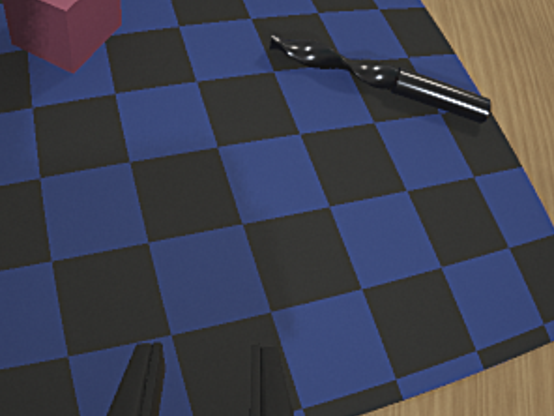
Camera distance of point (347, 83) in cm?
22.6
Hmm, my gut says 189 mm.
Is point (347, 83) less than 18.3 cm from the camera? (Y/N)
N
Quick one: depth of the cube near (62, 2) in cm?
18
